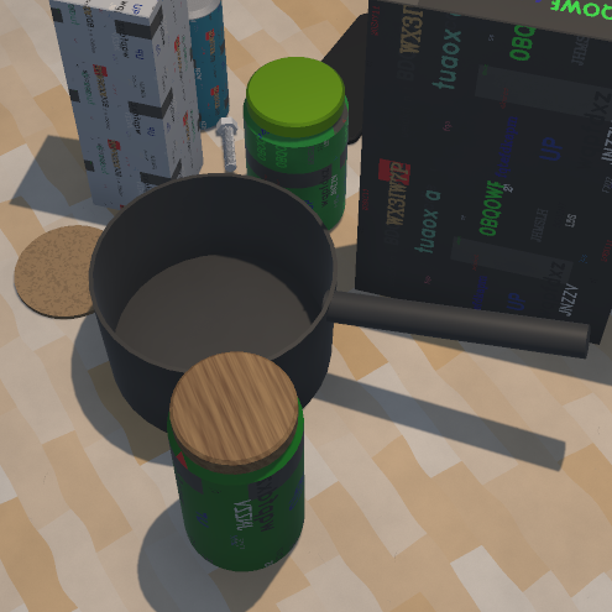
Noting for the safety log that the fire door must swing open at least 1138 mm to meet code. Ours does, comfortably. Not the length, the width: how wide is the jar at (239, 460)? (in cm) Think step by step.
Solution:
Depth ≈ 69.3 cm
Endpoints: (172, 461), (303, 461)
Span in pixels = 303 − 172 = 131 px
Focal length ≈ 1200 px
True span = depth × span in pixels ÷ focal length = 69.3 × 131 ÷ 1200 = 7.6 cm
